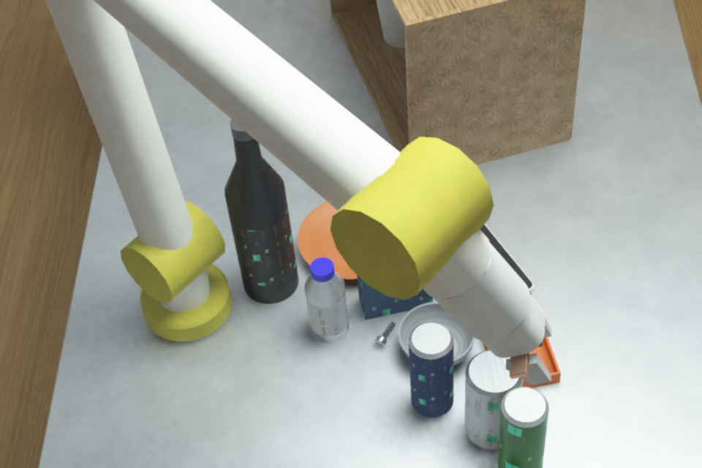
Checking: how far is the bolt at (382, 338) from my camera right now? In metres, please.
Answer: roughly 1.56 m
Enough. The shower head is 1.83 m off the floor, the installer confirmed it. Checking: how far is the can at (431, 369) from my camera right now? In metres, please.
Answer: roughly 1.41 m
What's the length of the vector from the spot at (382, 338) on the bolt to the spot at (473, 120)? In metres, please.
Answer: roughly 0.35 m
